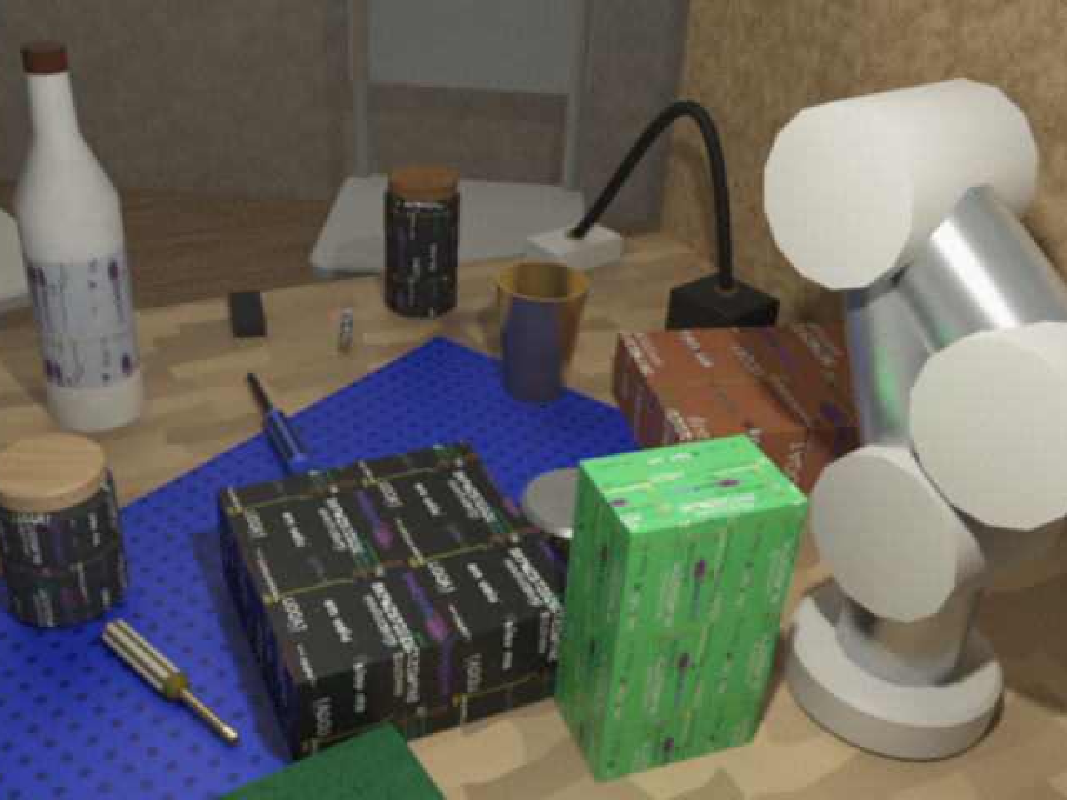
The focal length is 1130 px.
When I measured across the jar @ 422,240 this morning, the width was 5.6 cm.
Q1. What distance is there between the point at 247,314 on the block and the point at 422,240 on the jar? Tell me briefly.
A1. 14.8 cm

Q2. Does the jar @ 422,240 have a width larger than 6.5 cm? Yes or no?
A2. No

